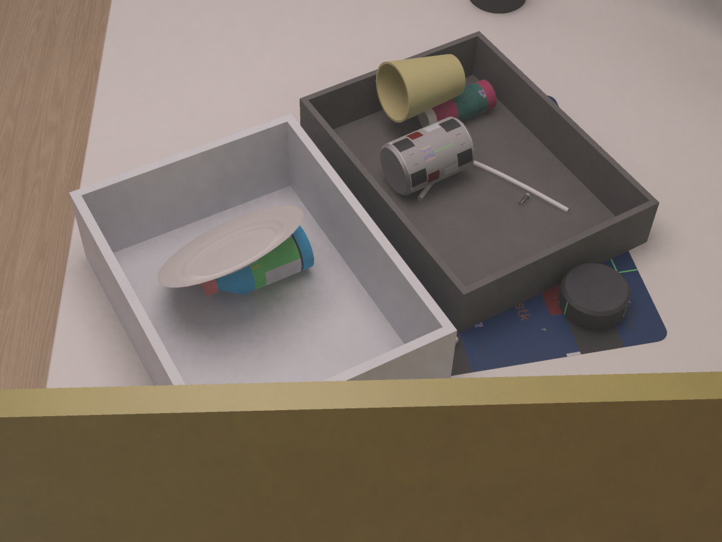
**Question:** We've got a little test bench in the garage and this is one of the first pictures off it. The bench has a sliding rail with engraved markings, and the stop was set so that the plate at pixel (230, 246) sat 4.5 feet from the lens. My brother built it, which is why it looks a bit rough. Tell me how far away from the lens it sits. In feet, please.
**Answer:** 4.5 feet from the camera.

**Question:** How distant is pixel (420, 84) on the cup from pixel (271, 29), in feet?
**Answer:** I get 1.2 feet.

